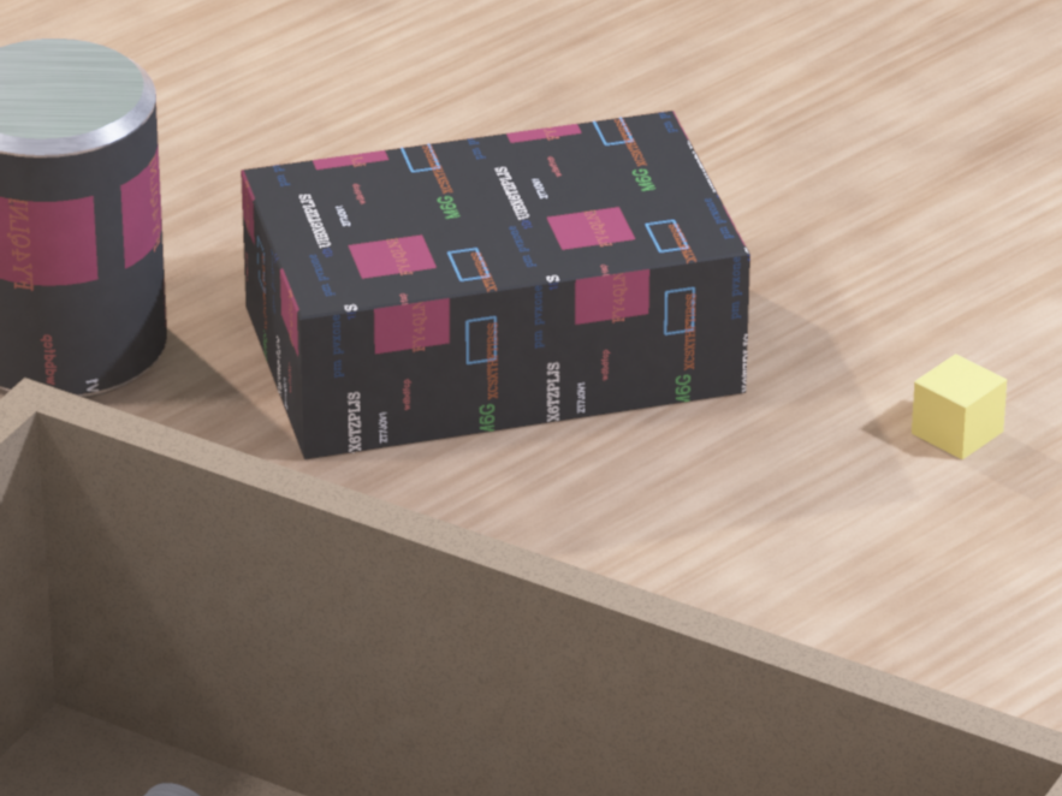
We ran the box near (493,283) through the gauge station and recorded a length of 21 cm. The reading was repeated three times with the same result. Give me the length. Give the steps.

Real size ≈ 21.0 cm (as stated)
There's nothing to calculate: the length is 21.0 cm.
